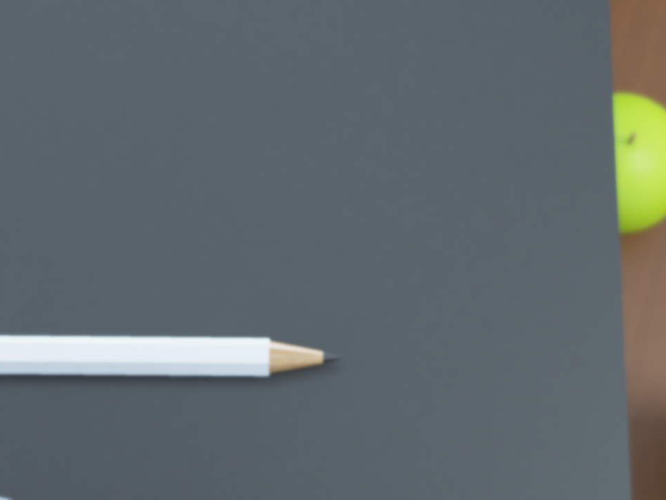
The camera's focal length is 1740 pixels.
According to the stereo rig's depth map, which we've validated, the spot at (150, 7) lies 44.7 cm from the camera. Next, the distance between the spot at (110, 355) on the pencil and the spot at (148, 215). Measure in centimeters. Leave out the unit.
3.9
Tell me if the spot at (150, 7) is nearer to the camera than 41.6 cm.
No.
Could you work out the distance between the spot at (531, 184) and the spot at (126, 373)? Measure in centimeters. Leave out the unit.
11.1
